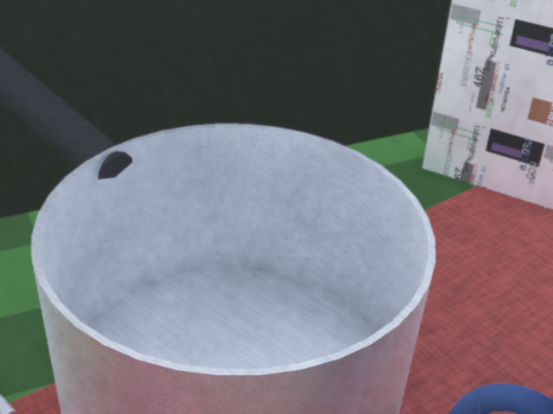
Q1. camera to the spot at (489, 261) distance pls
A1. 20.2 inches

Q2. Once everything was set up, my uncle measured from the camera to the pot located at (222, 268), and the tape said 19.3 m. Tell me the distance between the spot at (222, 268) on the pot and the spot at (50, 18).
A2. 16.8 inches

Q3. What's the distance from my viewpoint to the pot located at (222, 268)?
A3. It looks closer to 19.3 inches, so I'd double-check that 19.3 m.

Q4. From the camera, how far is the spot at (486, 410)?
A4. 12.4 inches

